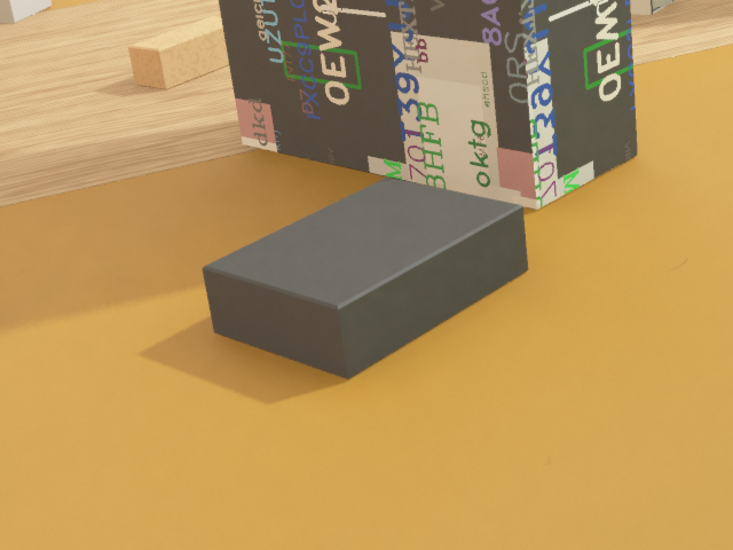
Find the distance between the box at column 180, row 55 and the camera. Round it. 28 inches.
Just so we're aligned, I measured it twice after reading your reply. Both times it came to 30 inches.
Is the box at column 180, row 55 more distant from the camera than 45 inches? No.
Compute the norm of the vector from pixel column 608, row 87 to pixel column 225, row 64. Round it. 12 inches.
